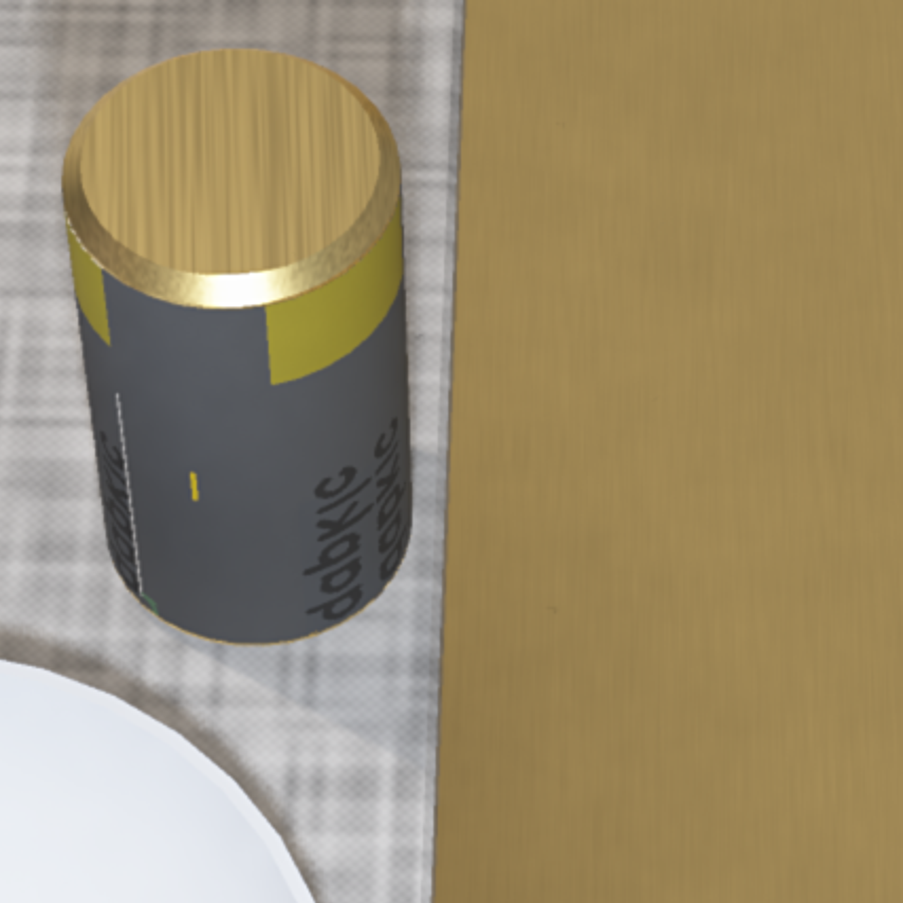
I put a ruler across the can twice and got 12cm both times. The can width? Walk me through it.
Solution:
Physical size ≈ 12.0 cm (your figure)
Answer: 12.0 cm
